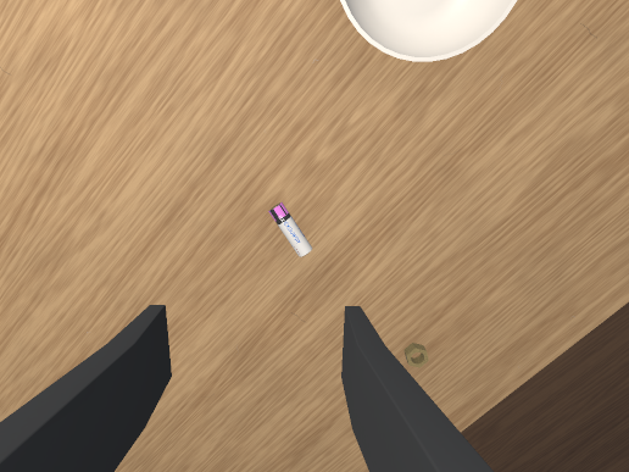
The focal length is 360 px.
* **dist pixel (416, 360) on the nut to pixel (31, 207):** 15.3 in
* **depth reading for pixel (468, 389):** 14.8 in
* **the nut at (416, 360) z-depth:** 14.2 in
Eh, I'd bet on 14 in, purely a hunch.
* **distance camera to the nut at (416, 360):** 14.2 in
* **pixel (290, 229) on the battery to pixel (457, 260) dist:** 6.1 in
